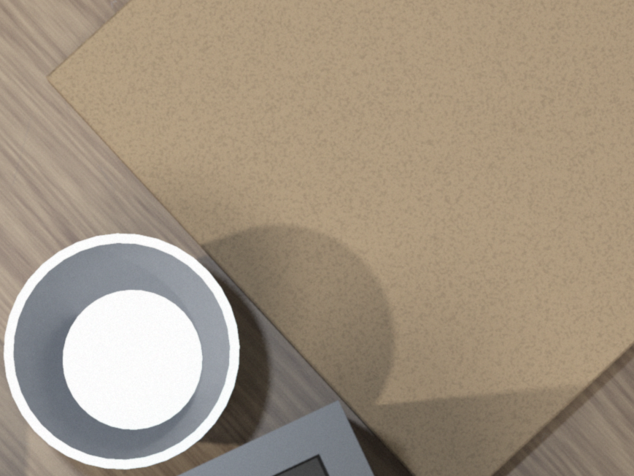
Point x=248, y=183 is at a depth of 144 cm.
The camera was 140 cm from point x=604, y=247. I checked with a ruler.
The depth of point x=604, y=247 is 140 cm.
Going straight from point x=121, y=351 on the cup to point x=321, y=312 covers 8 cm.
